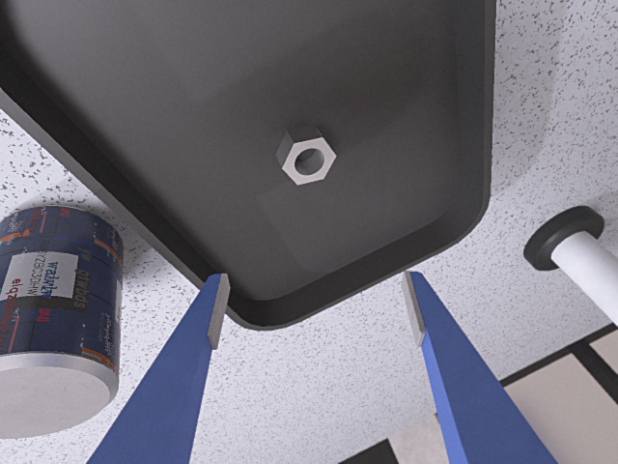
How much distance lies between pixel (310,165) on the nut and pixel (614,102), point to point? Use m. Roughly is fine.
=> Roughly 0.28 m in a straight line.
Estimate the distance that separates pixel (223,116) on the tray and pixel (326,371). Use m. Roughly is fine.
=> My estimate is 0.39 m.
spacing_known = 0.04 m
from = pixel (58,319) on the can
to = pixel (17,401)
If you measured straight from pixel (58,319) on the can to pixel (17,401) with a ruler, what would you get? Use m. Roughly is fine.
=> I get 0.04 m.
